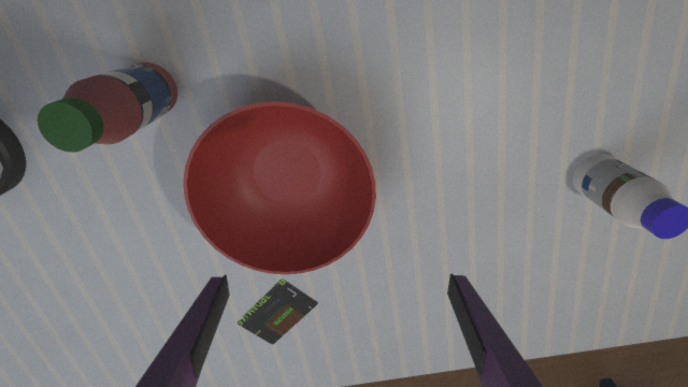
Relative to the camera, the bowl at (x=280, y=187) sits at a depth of 14.6 inches.
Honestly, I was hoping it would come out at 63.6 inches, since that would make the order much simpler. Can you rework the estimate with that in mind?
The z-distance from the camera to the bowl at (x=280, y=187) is 14.6 inches.
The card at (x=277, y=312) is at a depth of 17.5 inches.
